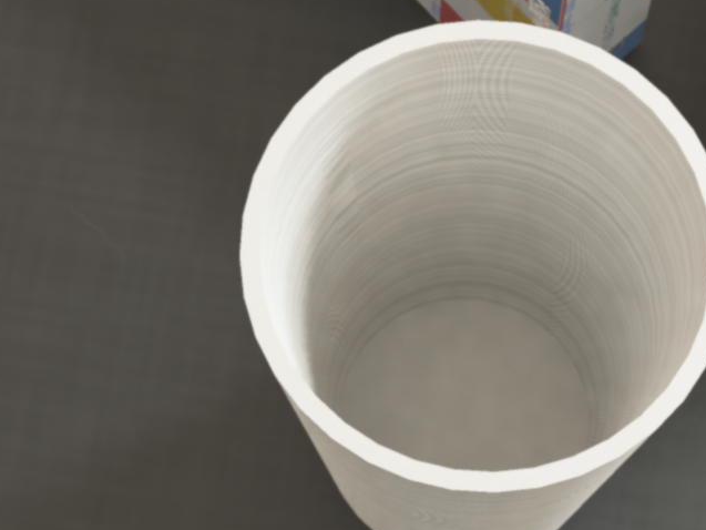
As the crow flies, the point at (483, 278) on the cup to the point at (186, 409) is 6 centimeters.
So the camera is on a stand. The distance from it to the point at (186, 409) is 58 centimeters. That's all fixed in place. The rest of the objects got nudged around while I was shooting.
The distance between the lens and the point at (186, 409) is 58 centimeters.
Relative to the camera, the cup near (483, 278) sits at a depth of 57 centimeters.
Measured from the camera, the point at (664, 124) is 48 centimeters away.
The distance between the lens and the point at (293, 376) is 46 centimeters.
